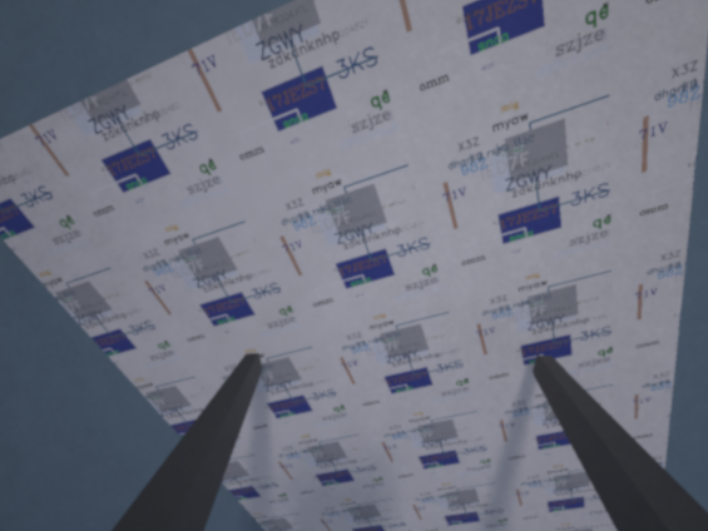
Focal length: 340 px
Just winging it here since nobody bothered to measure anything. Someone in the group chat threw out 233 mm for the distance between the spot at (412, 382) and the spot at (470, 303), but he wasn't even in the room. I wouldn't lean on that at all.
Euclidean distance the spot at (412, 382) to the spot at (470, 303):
42 mm
